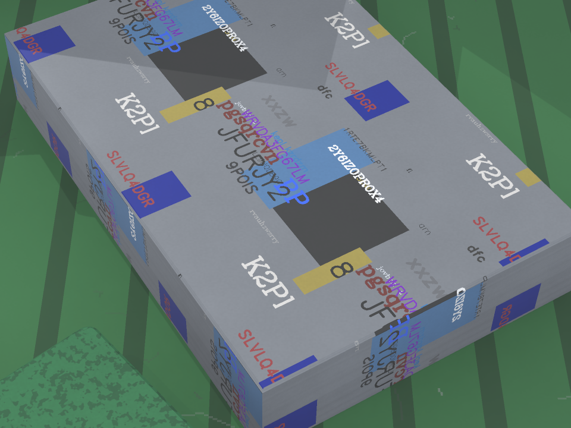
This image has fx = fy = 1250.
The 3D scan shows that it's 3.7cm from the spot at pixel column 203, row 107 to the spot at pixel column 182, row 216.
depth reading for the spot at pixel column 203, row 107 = 31.3cm
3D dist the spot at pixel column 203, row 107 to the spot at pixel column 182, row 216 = 3.7cm
